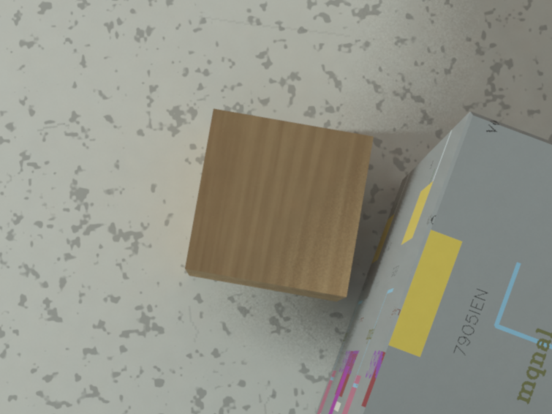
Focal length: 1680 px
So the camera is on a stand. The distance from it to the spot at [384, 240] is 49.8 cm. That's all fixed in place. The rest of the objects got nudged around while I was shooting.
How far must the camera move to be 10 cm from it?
39.8 cm.
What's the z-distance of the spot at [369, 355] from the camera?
Approx. 39.6 cm.
